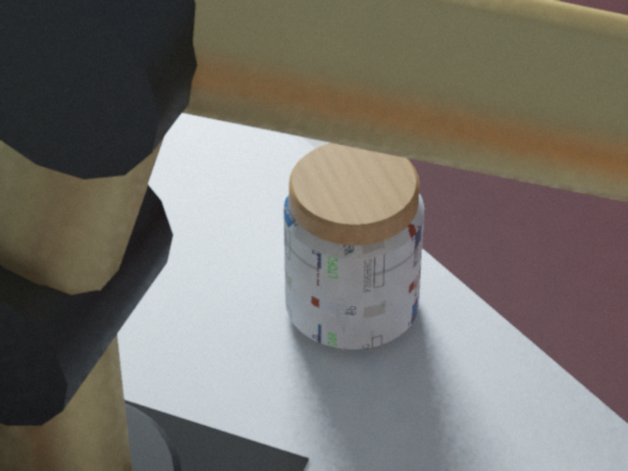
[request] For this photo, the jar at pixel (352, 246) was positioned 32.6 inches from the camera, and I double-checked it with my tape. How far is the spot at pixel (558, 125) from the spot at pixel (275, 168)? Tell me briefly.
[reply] Straight line: 15.2 inches.
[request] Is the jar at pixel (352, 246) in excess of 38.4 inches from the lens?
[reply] No.
